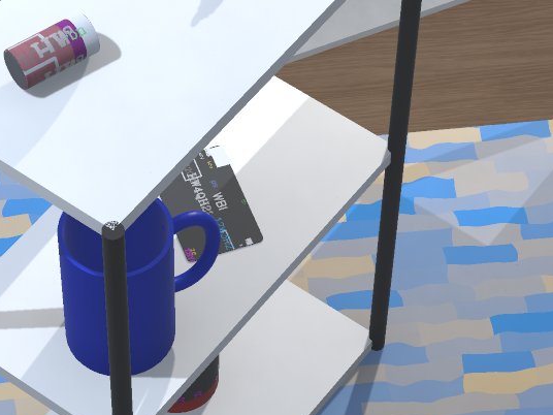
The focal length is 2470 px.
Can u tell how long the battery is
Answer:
That's around 0.05 metres.
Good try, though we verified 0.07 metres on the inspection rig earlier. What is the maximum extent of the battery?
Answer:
It's 0.07 metres long.
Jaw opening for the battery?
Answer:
0.03 metres
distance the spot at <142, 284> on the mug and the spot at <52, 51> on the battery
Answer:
I get 0.23 metres.
